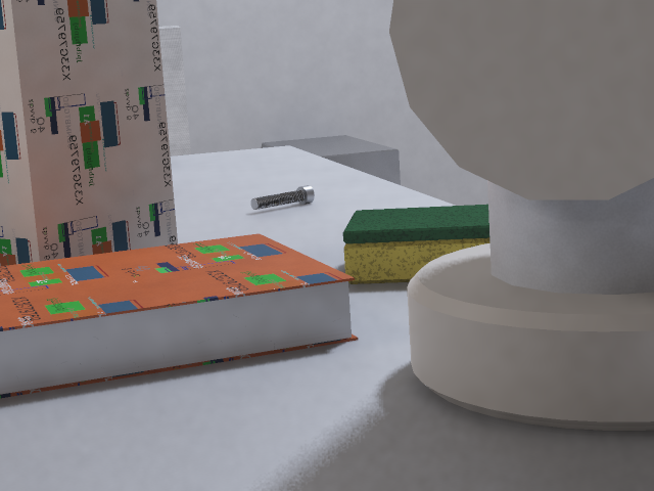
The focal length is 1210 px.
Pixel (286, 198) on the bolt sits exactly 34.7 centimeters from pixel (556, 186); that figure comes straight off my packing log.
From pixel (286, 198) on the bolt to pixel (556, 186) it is 34.7 centimeters.
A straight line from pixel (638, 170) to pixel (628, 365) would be 4.1 centimeters long.
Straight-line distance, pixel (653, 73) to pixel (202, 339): 14.5 centimeters.
